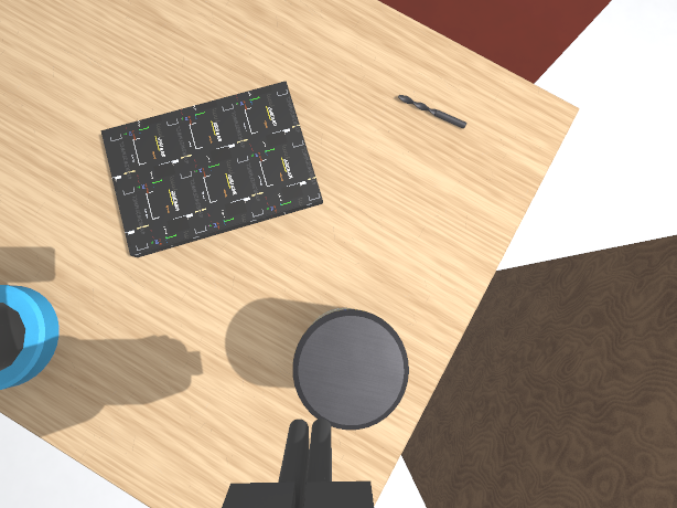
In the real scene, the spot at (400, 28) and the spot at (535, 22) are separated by 377 millimeters, point to point.
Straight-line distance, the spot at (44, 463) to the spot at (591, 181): 1839 millimeters.
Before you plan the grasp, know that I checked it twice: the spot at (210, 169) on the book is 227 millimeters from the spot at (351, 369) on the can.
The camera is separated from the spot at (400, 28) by 389 millimeters.
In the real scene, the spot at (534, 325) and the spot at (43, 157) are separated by 768 millimeters, point to point.
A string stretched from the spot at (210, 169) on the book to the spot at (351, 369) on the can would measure 227 millimeters.
